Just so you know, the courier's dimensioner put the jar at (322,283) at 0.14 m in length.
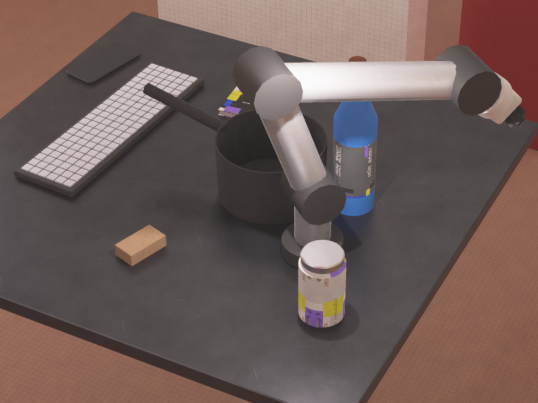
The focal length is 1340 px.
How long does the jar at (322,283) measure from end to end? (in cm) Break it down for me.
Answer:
Real size = 14.0 cm (as stated)
There's nothing to calculate: the length is 14.0 cm.
